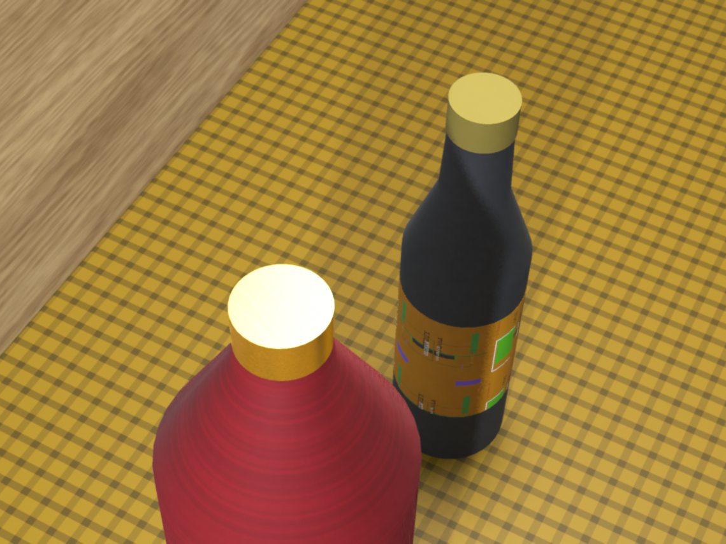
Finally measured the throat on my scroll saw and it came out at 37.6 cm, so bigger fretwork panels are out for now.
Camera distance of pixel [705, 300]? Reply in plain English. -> It's 79.3 cm away.
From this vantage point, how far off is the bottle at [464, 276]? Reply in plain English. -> That's 61 cm.
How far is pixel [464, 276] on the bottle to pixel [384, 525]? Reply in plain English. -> Close to 19.6 cm.
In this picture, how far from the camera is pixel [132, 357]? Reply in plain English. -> That's 75.9 cm.
